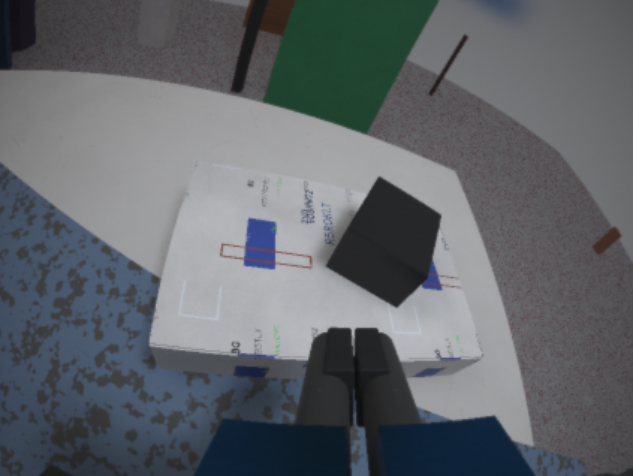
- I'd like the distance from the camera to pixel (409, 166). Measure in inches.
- The camera is separated from pixel (409, 166) by 14.3 inches.
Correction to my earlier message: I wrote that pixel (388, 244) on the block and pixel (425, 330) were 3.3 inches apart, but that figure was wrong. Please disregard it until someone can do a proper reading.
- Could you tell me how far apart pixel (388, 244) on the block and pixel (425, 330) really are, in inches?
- Measured in 3D, the distance from pixel (388, 244) on the block to pixel (425, 330) is 2.3 inches.
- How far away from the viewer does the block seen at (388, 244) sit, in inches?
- The block seen at (388, 244) sits 6.1 inches from the camera.
